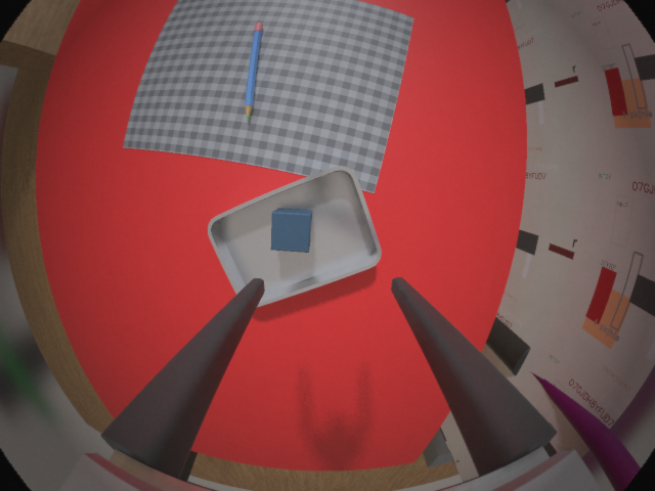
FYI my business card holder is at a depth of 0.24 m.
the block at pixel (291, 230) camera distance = 0.22 m
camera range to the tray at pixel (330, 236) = 0.27 m
